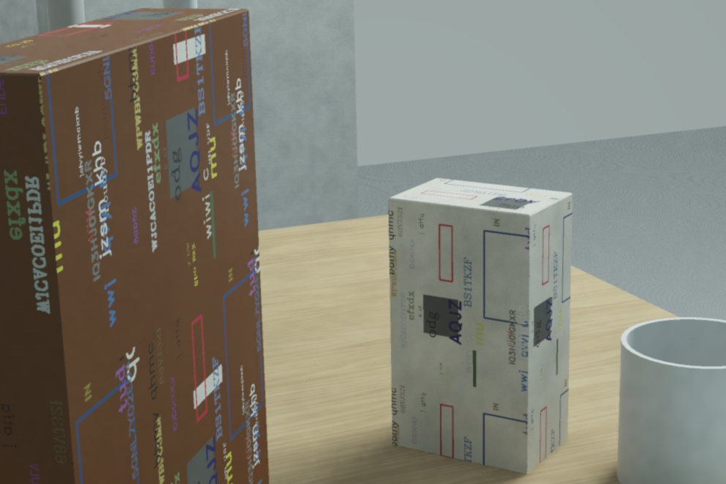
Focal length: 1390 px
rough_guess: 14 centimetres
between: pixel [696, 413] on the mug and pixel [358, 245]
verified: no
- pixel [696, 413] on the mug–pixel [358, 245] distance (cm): 62.9
